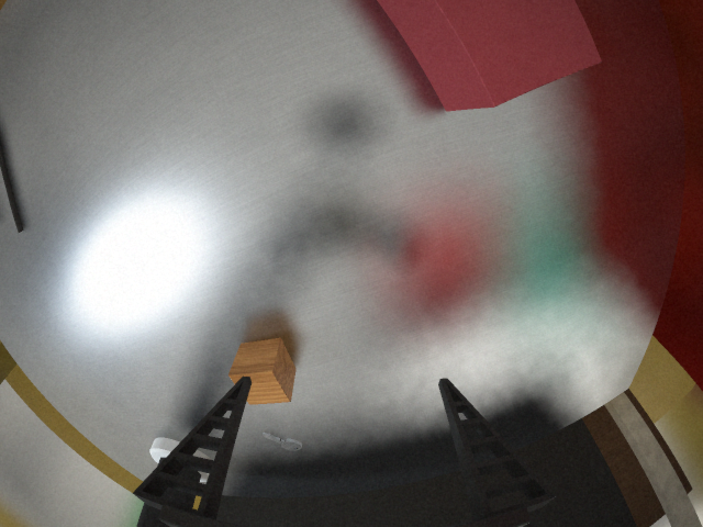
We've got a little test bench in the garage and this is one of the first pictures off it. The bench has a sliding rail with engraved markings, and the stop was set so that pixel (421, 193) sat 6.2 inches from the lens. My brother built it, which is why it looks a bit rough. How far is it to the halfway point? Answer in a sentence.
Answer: That comes to 3.1 inches.
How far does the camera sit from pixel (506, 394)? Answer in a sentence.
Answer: It's 9.7 inches away.
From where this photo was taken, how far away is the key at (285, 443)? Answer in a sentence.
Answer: That's 10.5 inches.
